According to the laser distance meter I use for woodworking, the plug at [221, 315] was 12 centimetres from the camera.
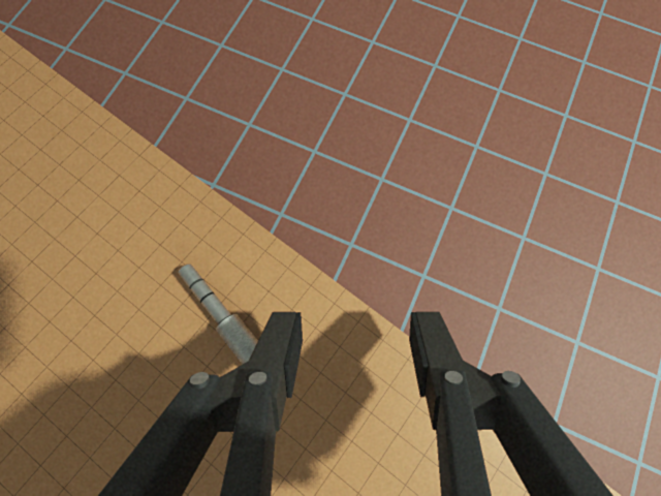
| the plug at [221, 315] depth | 12 centimetres |
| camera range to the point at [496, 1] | 15.5 centimetres |
